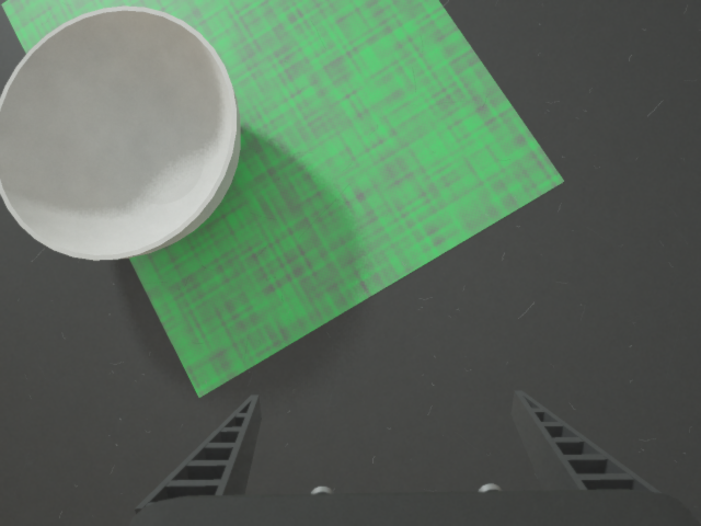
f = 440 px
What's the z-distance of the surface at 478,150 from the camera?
12.2 in.

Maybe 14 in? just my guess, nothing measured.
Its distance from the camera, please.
12.2 in.

